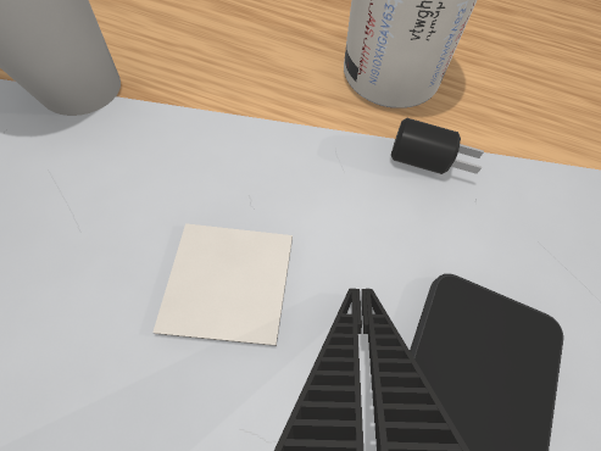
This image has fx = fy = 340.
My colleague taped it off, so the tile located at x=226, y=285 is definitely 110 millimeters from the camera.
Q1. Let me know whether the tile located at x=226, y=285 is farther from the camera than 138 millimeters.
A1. No

